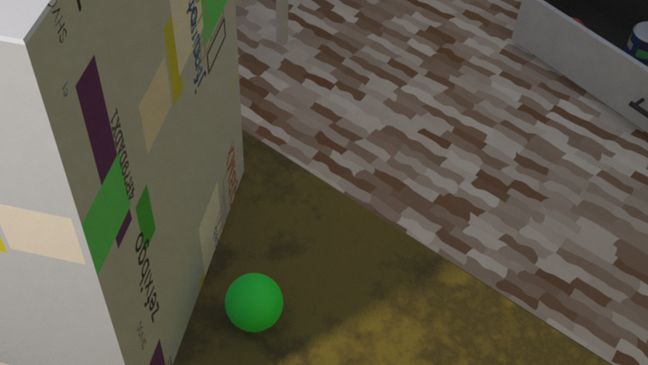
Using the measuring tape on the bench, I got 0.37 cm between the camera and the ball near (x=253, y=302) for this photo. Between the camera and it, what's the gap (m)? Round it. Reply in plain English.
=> 0.37 cm can't be right. It looks like about 0.37 m.
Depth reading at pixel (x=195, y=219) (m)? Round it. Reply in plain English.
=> Roughly 0.36 m from the viewpoint.
